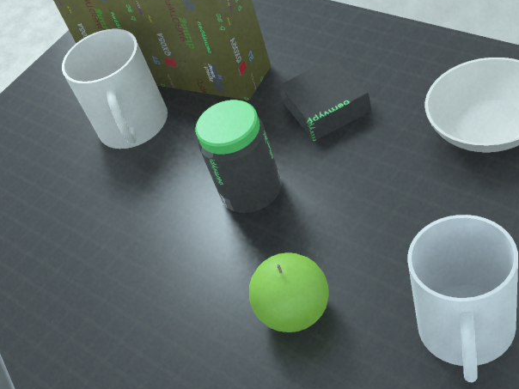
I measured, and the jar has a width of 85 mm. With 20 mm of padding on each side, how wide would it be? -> 125 mm.
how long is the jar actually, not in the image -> 154 mm.
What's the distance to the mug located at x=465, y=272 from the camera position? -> 880 mm.
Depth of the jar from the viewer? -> 972 mm.
